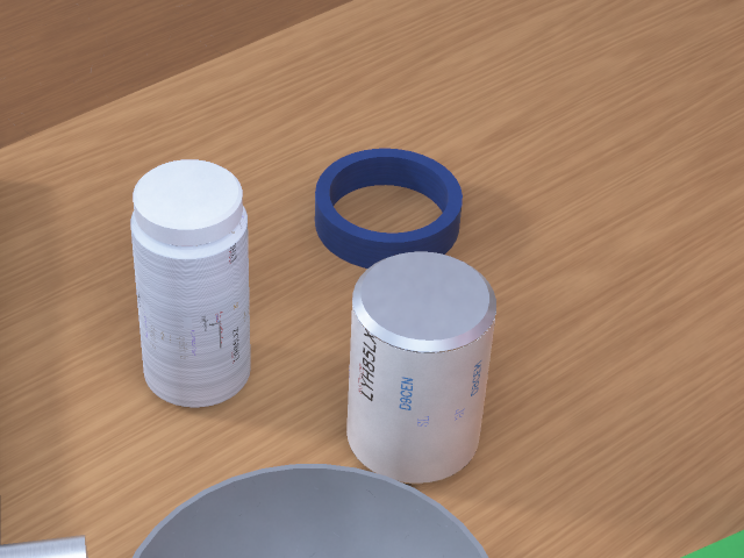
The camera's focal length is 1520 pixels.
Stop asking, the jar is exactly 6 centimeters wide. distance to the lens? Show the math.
True size = 6.0 cm (from the question)
Endpoints: (136, 285), (248, 281)
Size in the image = √((248 − 136)² + (285 − 281)²) = 112 px
Distance = focal length × true size ÷ size in the image = 1520 × 6.0 ÷ 112 = 81.4 cm
